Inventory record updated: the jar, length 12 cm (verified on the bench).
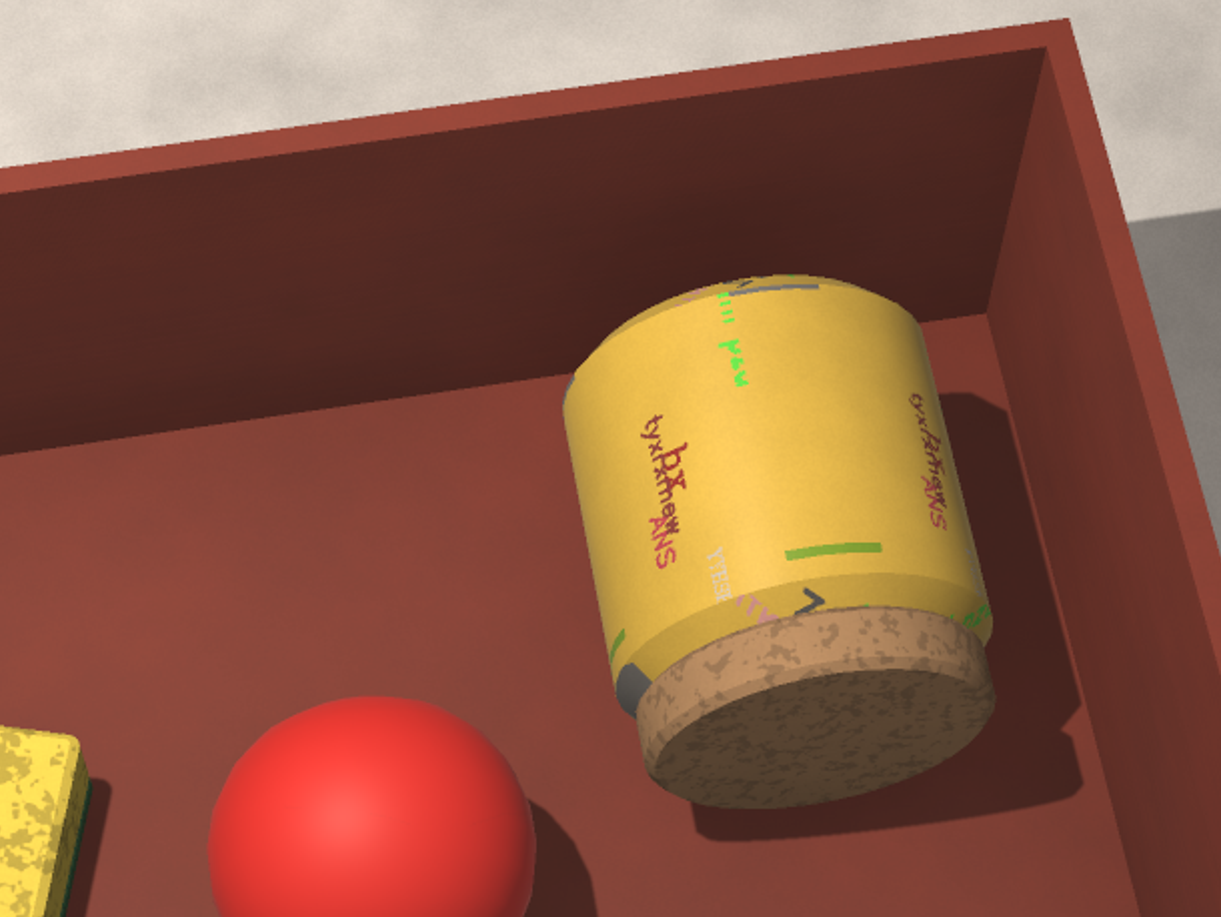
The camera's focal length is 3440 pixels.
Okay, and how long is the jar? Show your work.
True span ~ 12.0 cm, as given
So the length is 12.0 cm.
